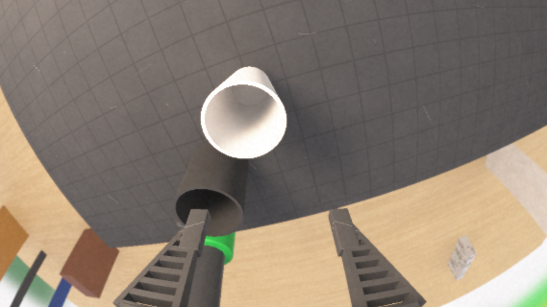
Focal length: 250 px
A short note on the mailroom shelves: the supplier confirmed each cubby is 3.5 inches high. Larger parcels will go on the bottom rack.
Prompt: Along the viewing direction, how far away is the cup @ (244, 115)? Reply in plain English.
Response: That's 10.4 inches.

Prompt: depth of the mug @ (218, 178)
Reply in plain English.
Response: Somewhere near 9.7 inches.

